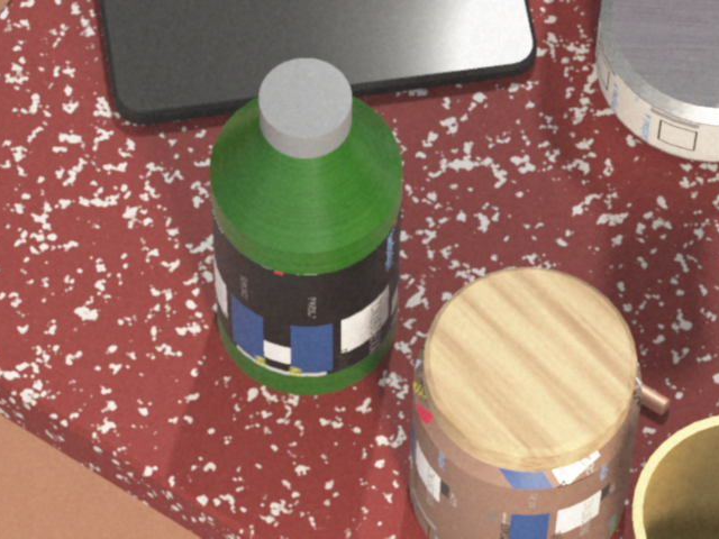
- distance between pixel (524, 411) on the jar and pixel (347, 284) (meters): 0.08
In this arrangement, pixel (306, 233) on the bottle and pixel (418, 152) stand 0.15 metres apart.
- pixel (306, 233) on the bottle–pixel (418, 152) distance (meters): 0.15
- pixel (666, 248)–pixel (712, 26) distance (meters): 0.08
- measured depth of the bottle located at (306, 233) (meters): 1.27
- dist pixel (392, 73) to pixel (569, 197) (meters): 0.08
